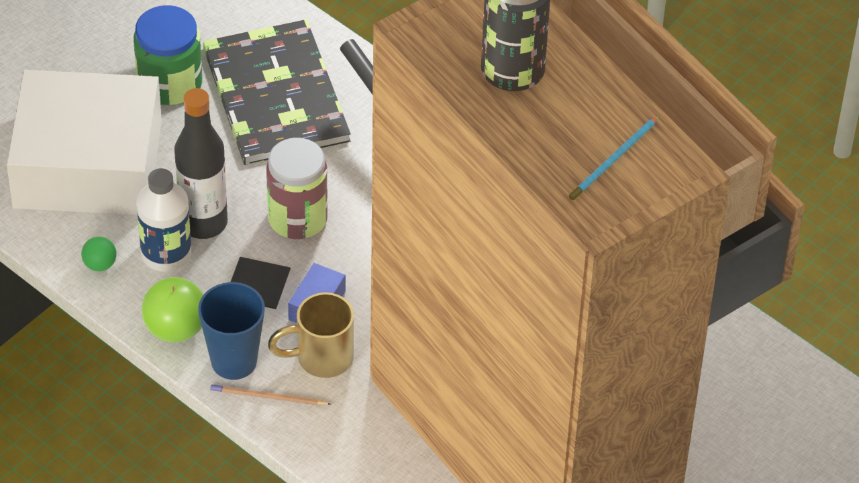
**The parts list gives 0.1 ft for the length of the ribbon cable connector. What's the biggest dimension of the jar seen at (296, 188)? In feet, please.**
about 0.4 ft

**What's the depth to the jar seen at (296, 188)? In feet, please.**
about 12.2 ft

